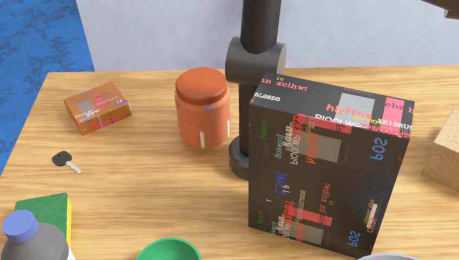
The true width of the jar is 0.08 meters.
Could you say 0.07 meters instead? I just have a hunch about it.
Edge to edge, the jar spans 0.08 meters.
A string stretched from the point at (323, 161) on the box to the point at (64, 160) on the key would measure 0.42 meters.
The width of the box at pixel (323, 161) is 0.16 meters.
